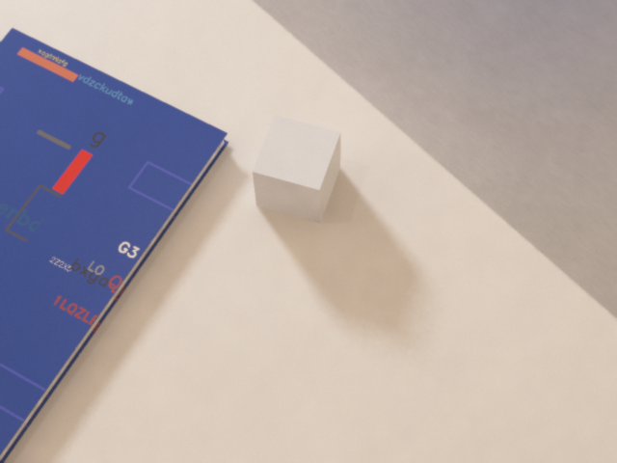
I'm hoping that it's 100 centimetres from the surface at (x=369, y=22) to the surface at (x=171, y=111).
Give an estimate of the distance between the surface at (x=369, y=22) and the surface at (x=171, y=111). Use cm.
113.1 centimetres.
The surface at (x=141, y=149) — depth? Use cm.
62 centimetres.
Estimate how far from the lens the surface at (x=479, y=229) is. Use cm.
60.8 centimetres.
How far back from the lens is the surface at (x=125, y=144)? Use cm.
62.2 centimetres.
